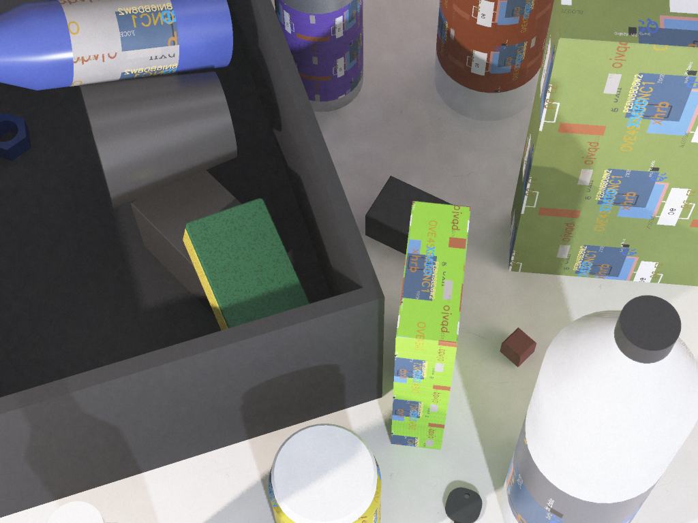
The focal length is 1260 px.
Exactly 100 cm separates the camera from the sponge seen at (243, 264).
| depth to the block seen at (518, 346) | 106.1 cm |
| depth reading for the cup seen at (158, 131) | 99.9 cm |
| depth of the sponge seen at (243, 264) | 100 cm |
